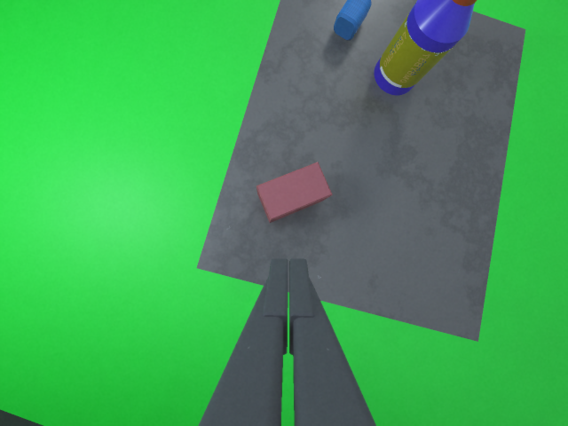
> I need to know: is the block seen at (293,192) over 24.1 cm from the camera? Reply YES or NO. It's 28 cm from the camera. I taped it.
YES
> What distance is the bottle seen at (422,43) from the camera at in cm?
27.8
